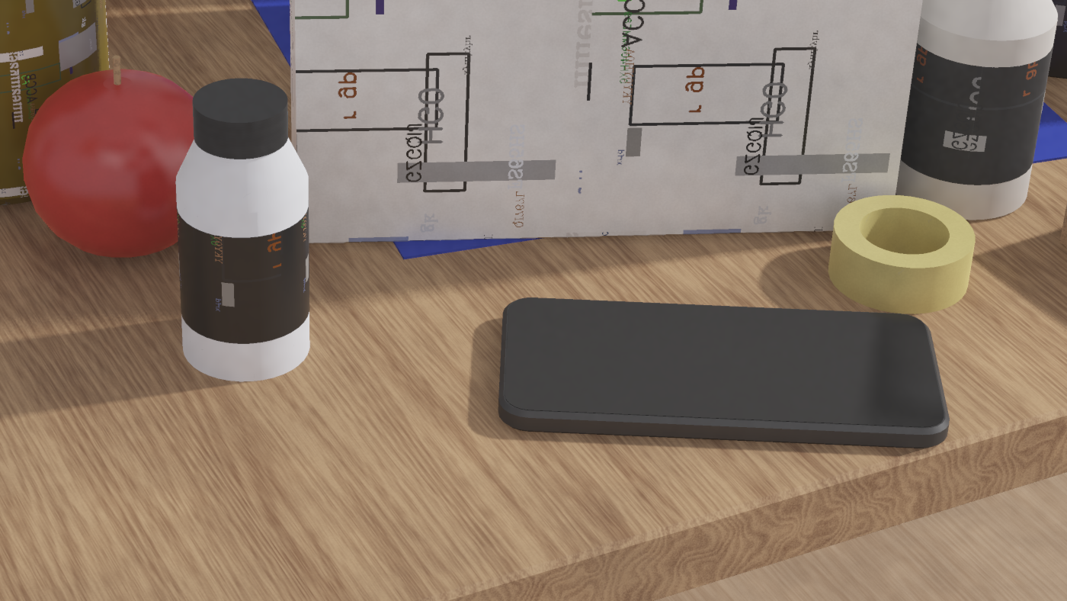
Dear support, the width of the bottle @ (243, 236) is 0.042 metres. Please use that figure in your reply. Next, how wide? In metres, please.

0.042 metres

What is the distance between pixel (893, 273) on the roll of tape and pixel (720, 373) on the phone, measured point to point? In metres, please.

0.084 metres

